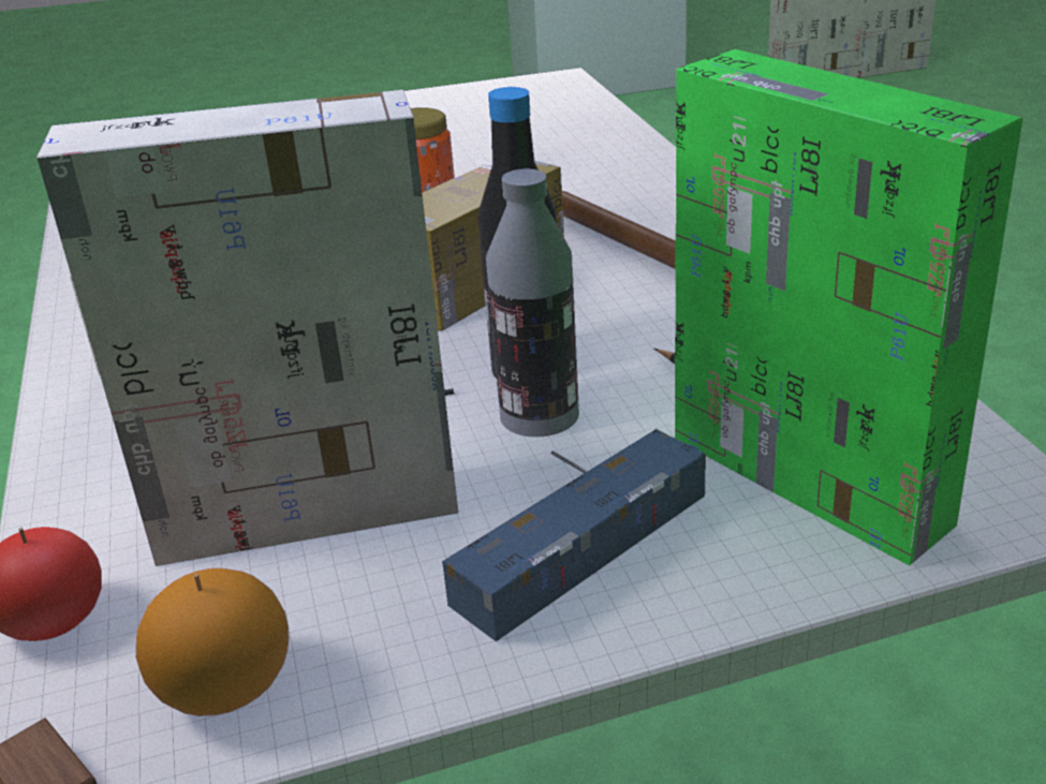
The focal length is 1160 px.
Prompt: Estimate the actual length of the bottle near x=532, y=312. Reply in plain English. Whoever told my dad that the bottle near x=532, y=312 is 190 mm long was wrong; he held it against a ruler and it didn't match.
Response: It comes to about 199 mm.

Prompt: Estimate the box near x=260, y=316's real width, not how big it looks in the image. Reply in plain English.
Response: It measures about 197 mm.

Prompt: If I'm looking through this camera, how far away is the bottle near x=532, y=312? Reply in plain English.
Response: About 811 mm.

